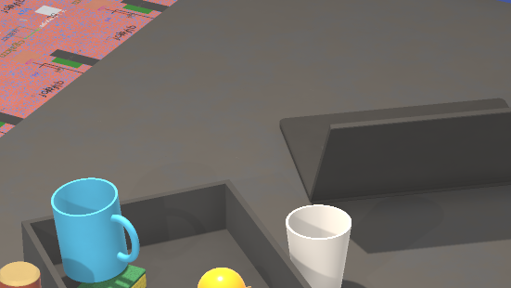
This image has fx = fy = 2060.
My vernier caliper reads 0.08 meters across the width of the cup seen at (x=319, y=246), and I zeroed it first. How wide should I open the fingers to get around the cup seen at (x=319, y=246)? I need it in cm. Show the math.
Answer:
Physical span ≈ 8.0 cm (your figure)
Answer: 8.0 cm
